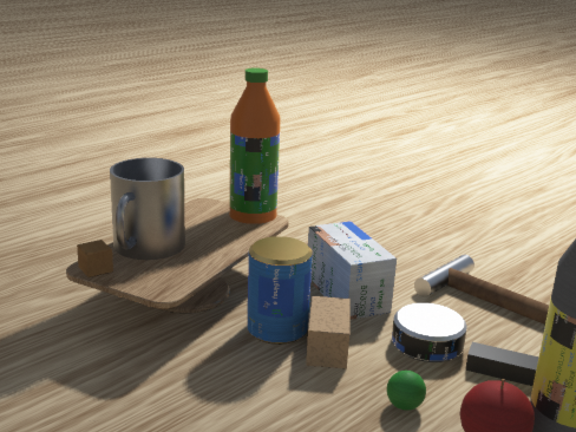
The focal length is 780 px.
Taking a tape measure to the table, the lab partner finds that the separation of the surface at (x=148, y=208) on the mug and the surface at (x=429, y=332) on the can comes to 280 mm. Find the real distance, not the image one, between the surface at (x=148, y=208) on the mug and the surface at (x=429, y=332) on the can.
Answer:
280 mm
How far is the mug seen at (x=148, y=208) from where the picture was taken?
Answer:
719 mm
